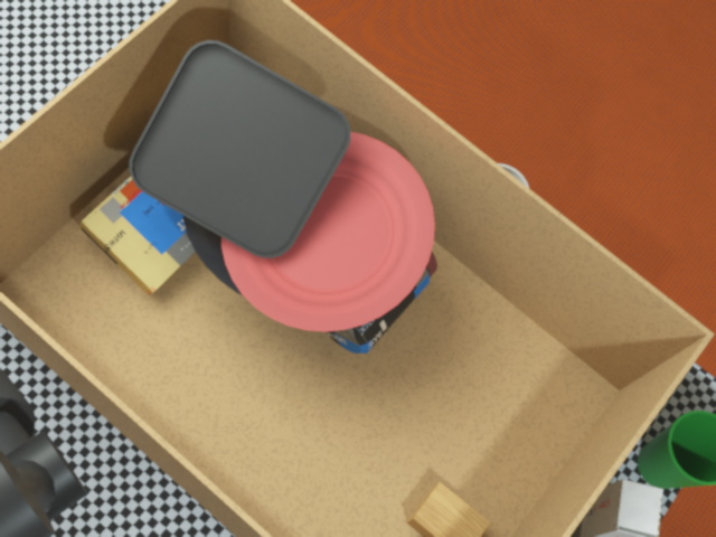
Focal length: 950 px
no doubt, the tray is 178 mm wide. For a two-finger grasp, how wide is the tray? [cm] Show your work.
True size = 17.8 cm (as stated)
No estimate is needed, so the answer is 17.8 cm.
